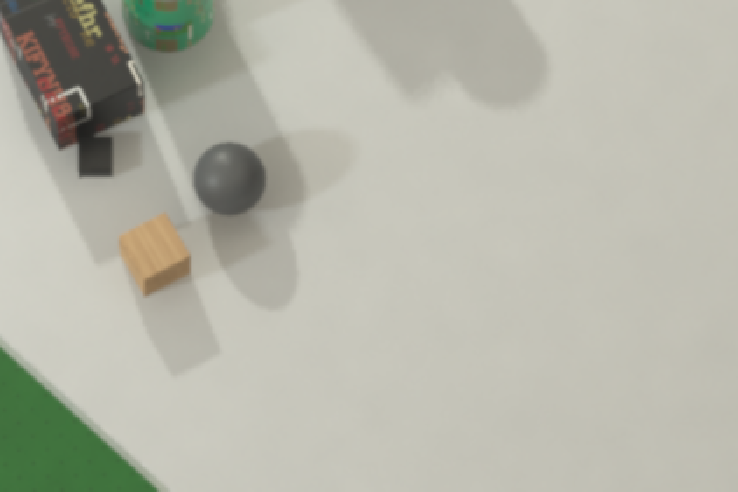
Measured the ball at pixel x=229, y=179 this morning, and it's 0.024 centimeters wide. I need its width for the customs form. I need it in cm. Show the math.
0.024 centimeters can't be right, so I'll go by the picture.
Distance ≈ 262.3 cm
Endpoints: (193, 178), (264, 178)
Apparent span = 264 - 193 = 71 px
Focal length ≈ 3420 px
Actual span = distance * apparent span / focal length = 262.3 * 71 / 3420 = 5.4 cm
